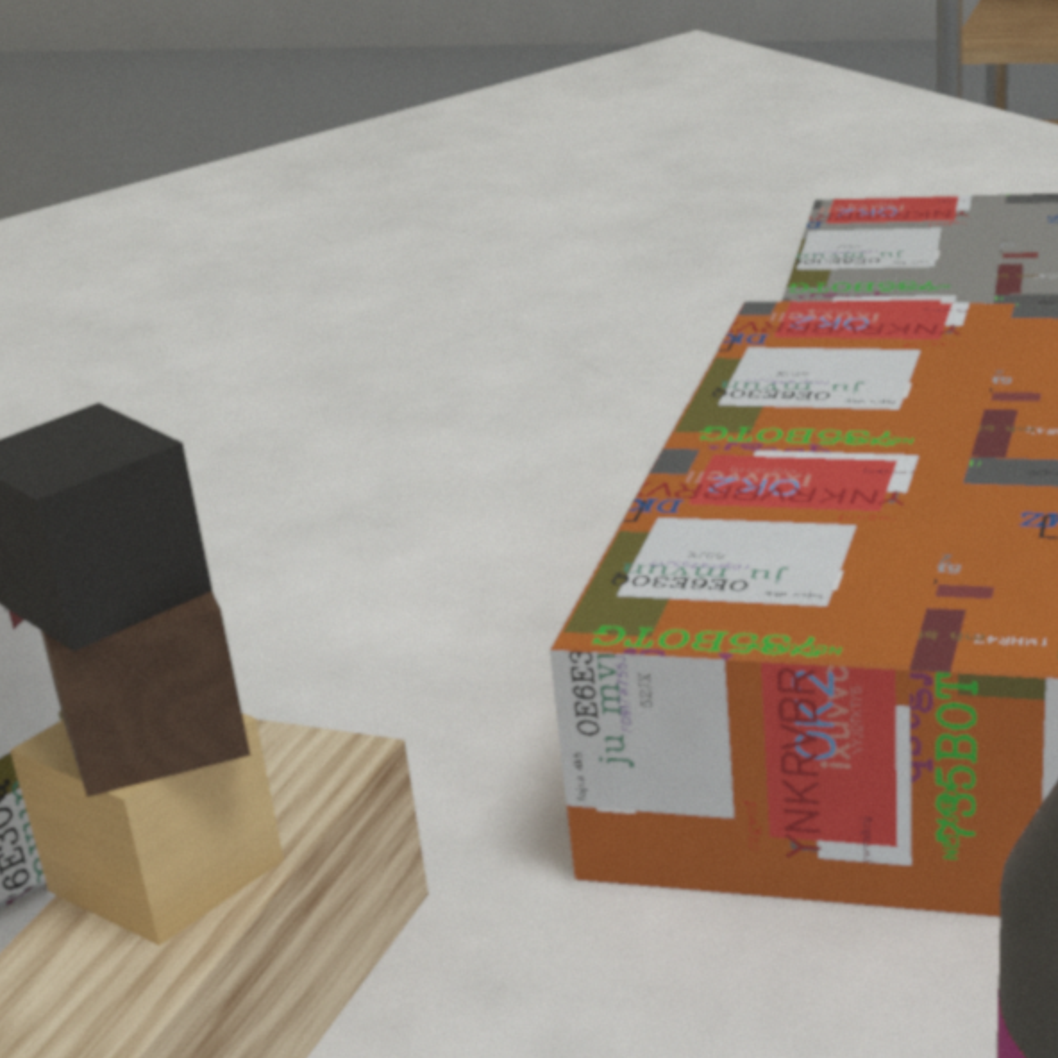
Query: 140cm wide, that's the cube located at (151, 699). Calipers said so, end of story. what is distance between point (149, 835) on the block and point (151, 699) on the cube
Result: 2.9cm
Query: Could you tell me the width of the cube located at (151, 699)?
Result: Roughly 3.4cm. The 140cm figure must have the wrong number or unit.
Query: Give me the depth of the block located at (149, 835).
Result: 43.9cm
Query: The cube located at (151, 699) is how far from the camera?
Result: 42.7cm
